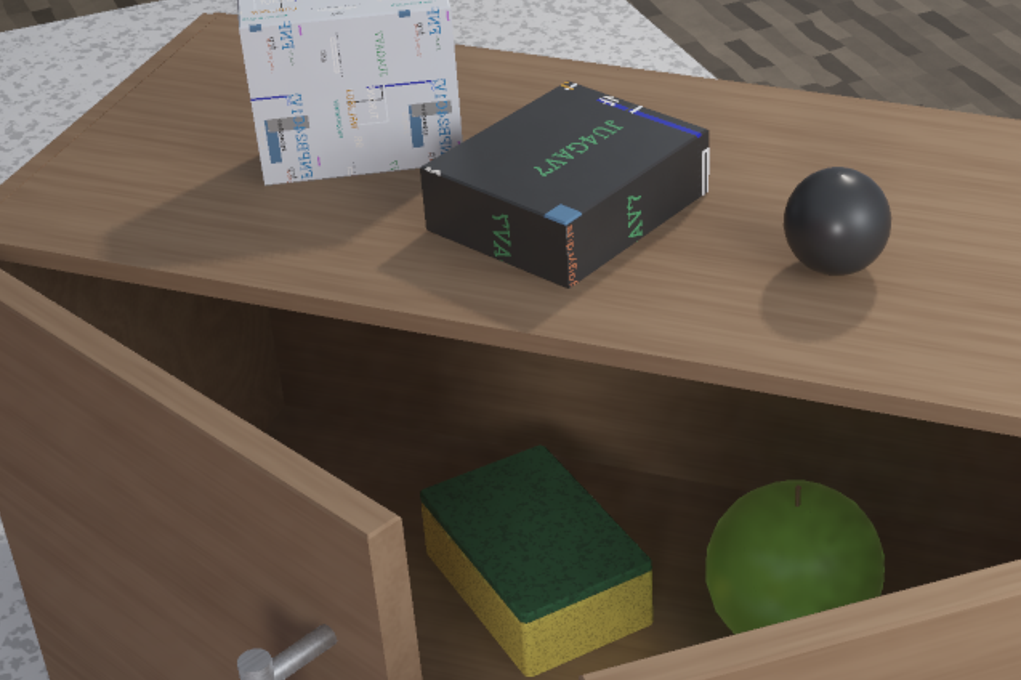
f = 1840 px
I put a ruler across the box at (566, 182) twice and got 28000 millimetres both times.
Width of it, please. That 28000 millimetres doesn't fit this picture. I'd estimate 98 millimetres.
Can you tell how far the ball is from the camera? ~660 millimetres
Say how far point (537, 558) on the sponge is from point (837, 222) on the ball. ~258 millimetres
